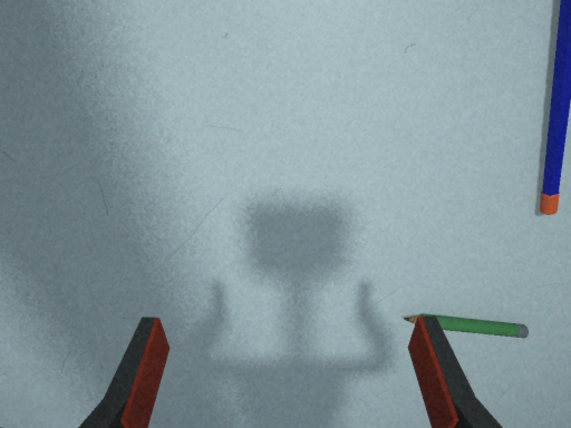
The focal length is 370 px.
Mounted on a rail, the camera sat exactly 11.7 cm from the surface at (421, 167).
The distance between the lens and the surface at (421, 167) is 11.7 cm.
